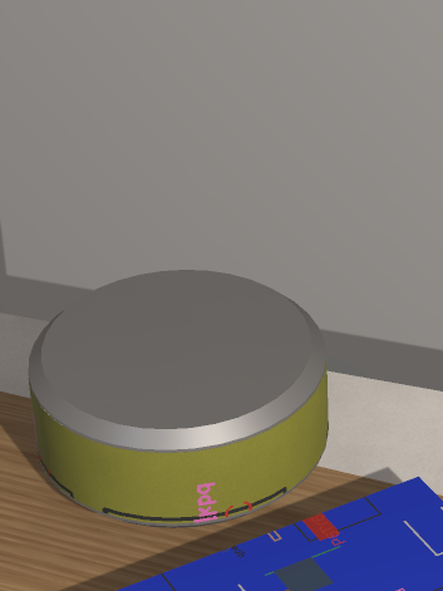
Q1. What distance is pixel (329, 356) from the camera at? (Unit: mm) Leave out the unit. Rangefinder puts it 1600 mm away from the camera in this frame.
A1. 1600

